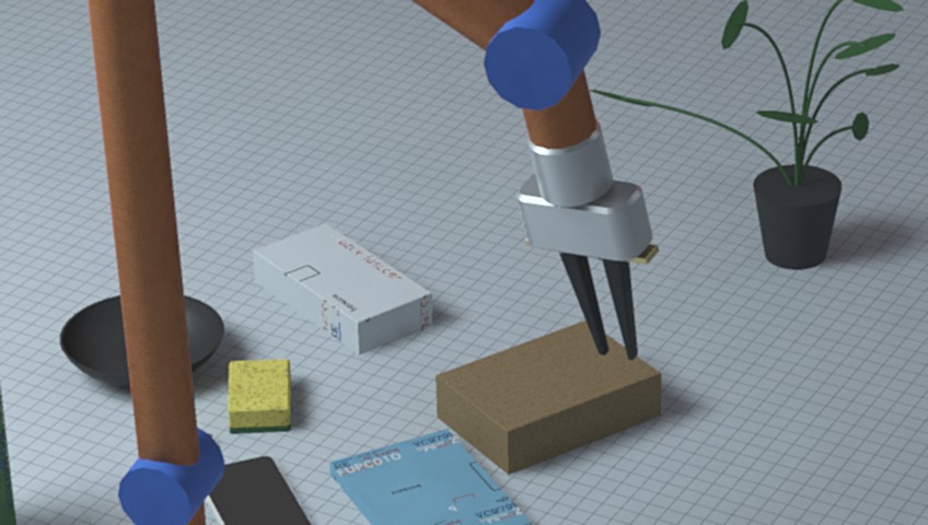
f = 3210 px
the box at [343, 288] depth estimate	10.3 feet
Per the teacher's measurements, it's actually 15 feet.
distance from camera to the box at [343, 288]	15 feet
